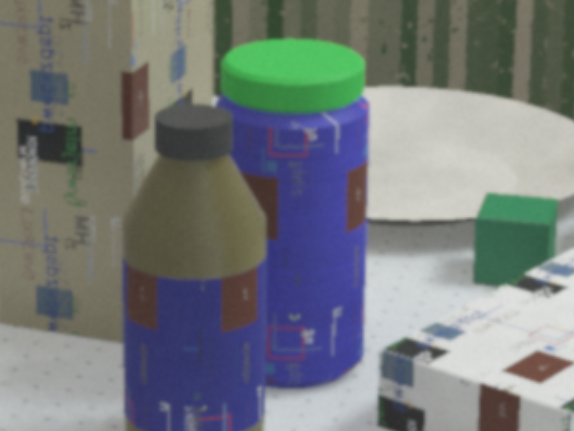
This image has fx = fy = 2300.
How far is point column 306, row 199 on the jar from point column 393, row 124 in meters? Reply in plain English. Somewhere around 0.347m.
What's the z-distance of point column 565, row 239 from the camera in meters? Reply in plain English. Somewhere near 1.144m.
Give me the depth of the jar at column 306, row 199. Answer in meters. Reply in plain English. It's roughly 0.94m from the lens.
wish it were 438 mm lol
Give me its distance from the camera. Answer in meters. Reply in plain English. 0.94m from the camera.
